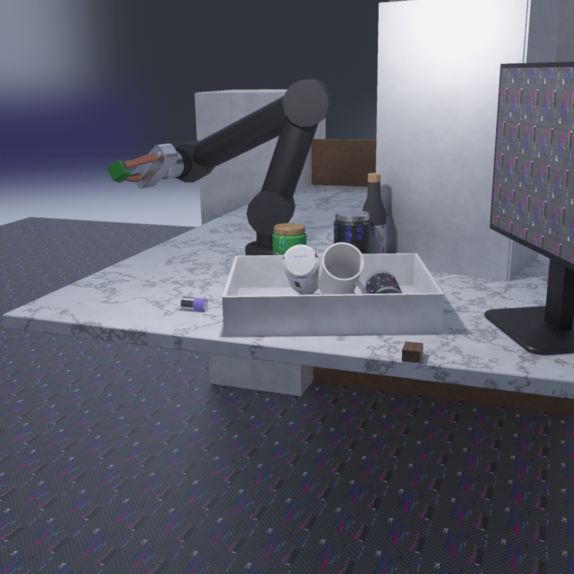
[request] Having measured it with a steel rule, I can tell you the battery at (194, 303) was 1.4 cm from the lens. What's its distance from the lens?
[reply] It looks closer to 1.443m, so I'd double-check that 1.4 cm.
